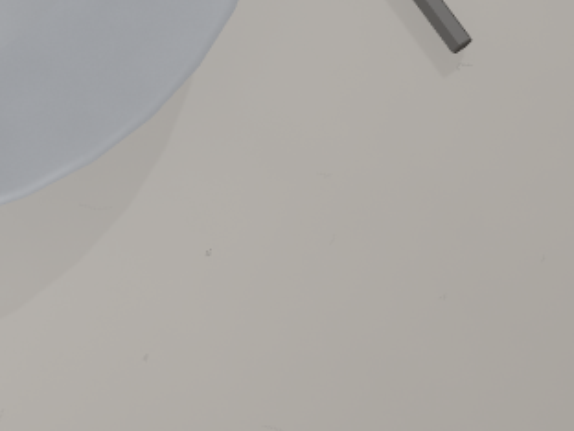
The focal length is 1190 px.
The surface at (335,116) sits 12 inches from the camera.
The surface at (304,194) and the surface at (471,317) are 2 inches apart.
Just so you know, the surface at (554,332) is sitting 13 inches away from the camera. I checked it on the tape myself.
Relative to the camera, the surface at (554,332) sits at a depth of 13 inches.
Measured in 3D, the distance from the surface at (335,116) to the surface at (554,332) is 3 inches.
